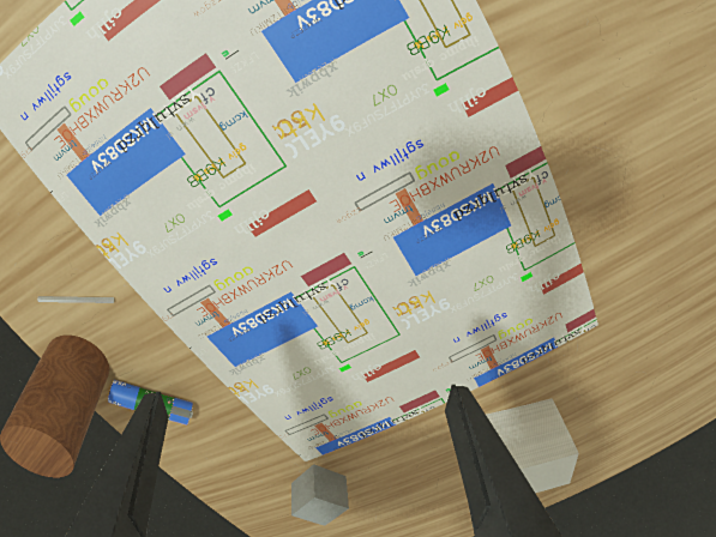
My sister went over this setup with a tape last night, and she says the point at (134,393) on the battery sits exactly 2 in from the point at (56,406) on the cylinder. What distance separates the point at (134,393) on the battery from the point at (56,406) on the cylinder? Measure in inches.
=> 2
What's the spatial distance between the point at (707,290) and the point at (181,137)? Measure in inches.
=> 11
